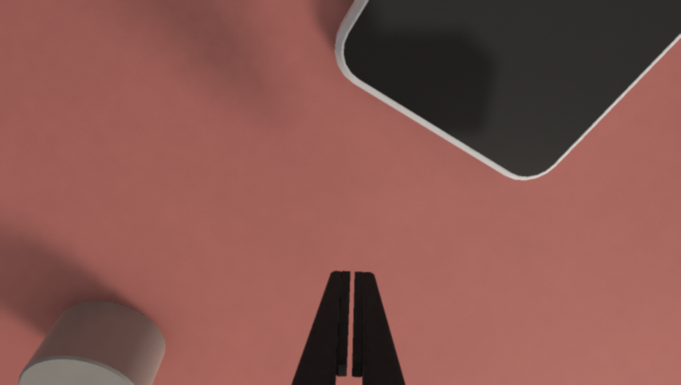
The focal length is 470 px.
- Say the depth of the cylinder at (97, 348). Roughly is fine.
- 15 cm
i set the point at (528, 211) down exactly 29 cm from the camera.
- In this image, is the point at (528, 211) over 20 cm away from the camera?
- Yes
